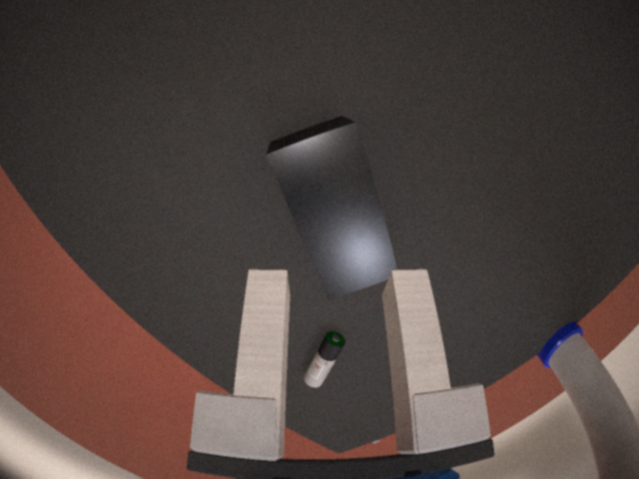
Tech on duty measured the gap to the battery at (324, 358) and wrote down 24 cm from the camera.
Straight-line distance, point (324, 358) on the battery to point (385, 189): 15 cm.
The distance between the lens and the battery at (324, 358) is 24 cm.
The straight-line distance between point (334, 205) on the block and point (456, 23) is 14 cm.
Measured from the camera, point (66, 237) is 18 cm away.
